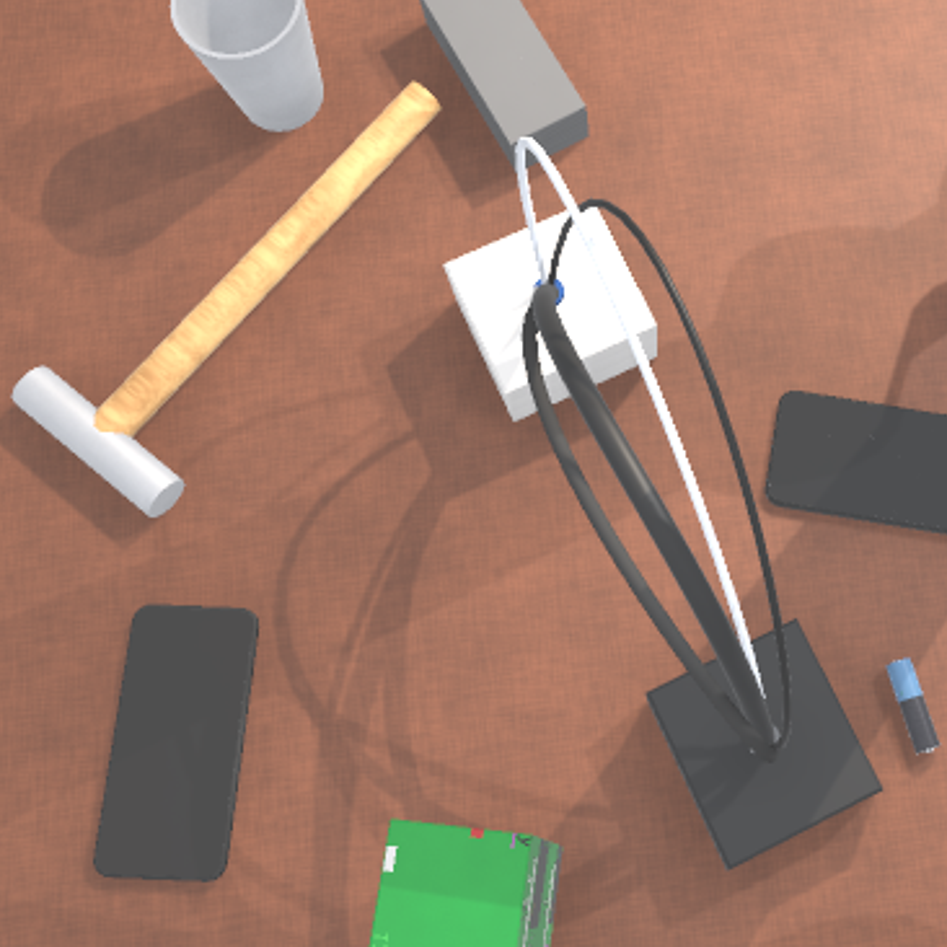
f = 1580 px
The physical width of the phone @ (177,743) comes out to 2.7 in.
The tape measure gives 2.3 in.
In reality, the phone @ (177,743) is 2.3 in wide.
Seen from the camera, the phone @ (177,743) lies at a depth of 28.5 in.
